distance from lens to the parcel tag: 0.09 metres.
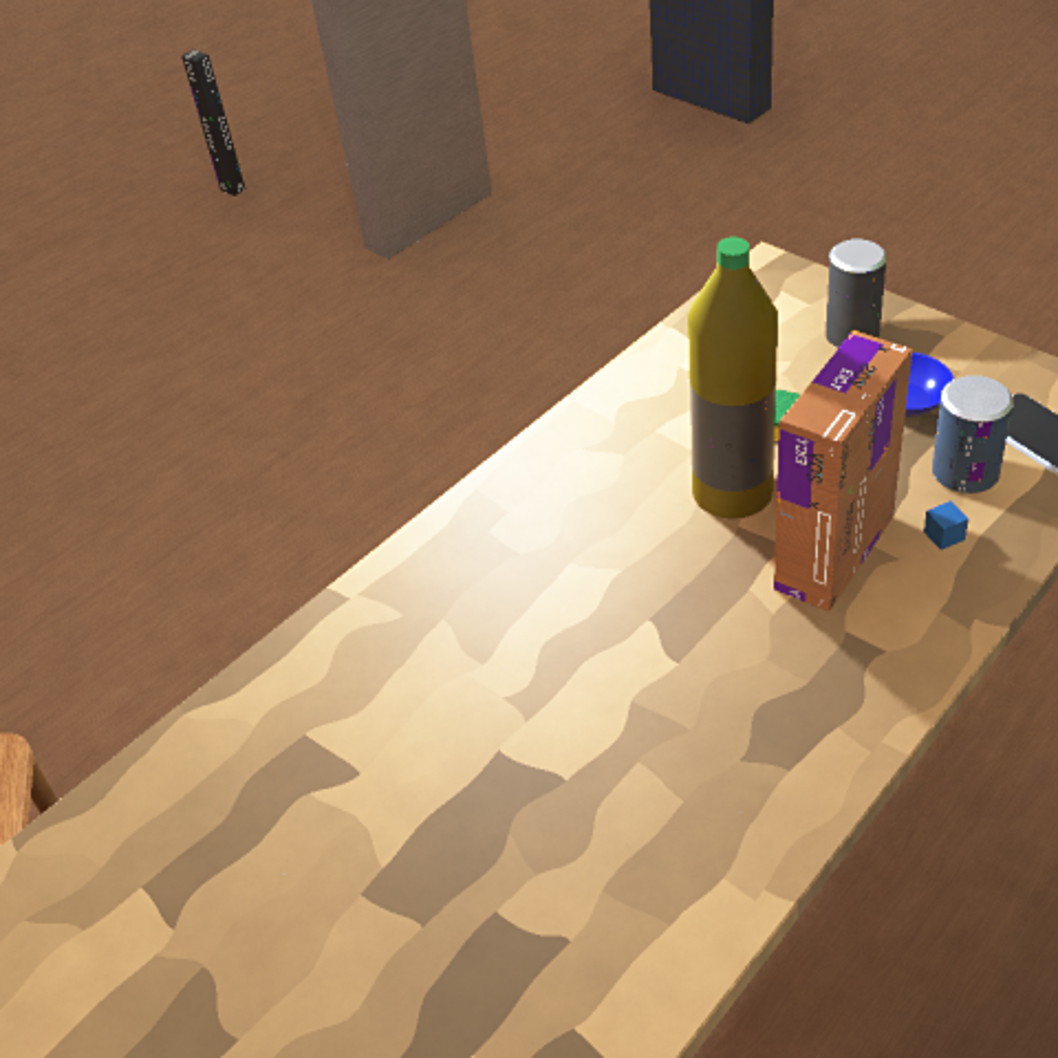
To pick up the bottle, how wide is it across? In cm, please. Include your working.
Distance ≈ 137.1 cm
Endpoints: (691, 378), (774, 378)
Size in pixels = 774 − 691 = 83 px
Focal length ≈ 1390 px
Real size = distance × size in pixels / focal length = 137.1 × 83 / 1390 = 8.2 cm
